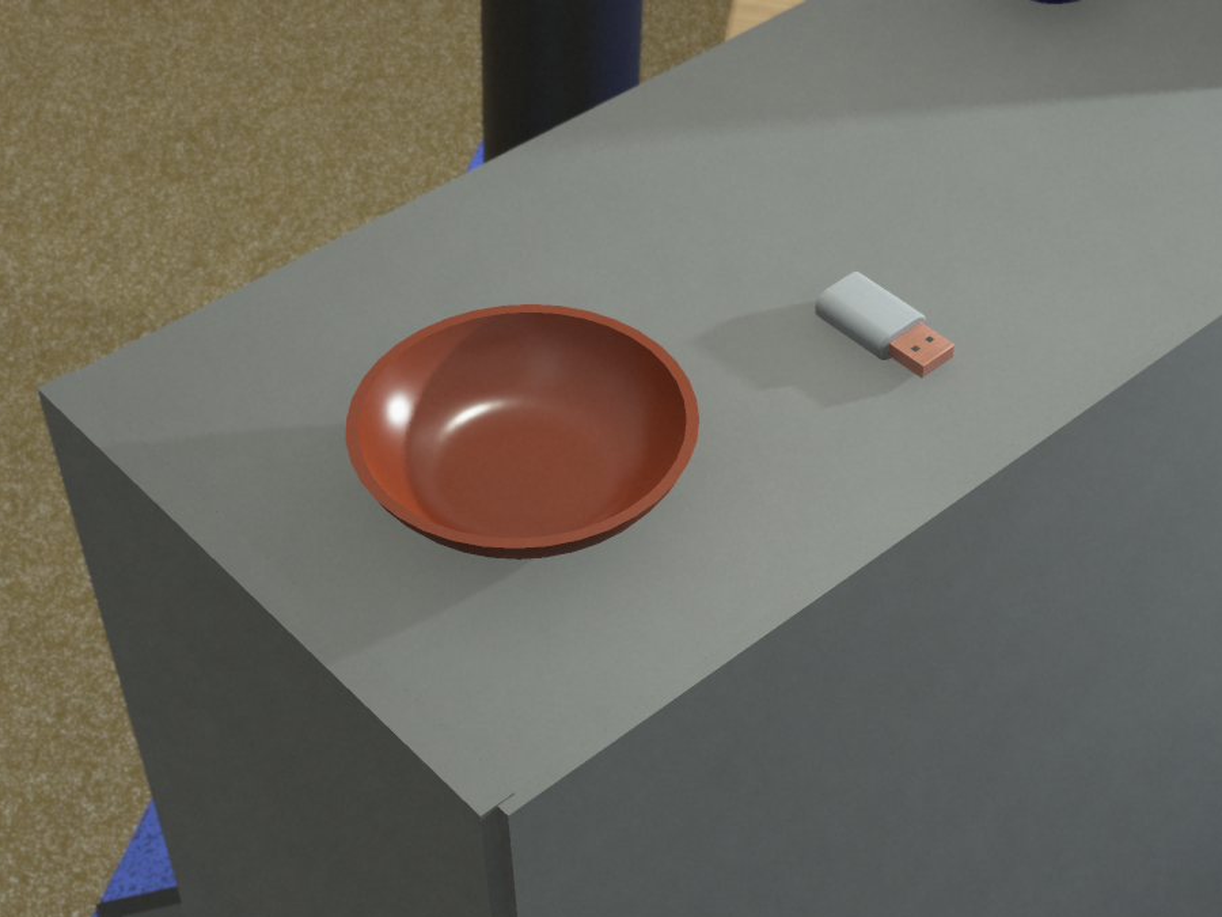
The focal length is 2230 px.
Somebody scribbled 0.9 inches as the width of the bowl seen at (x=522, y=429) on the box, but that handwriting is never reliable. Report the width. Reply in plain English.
Around 3.2 inches, I'd say.
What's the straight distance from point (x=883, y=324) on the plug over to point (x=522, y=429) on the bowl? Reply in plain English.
My estimate is 3.8 inches.
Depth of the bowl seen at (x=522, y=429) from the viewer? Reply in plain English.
Estimated at 21.4 inches.
